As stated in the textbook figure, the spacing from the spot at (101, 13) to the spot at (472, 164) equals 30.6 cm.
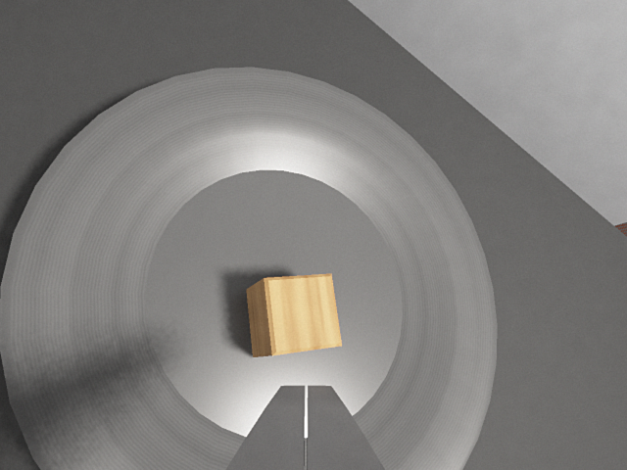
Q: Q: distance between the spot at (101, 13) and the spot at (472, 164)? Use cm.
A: 30.6 cm
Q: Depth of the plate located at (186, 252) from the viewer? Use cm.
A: 25.7 cm
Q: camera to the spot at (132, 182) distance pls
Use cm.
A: 24.6 cm
